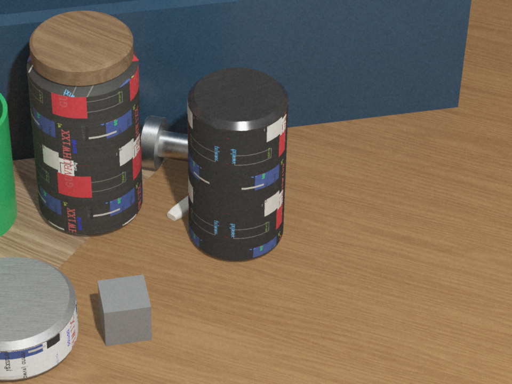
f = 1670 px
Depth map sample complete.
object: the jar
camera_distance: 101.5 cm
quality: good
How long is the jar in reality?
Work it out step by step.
Distance = 101.5 cm (as stated)
Endpoints: (80, 10), (88, 234)
Span in the image = sqrt((88 - 80)^2 + (234 - 10)^2) = 224 px
True span = distance * span in the image / focal length = 101.5 * 224 / 1670 = 13.6 cm
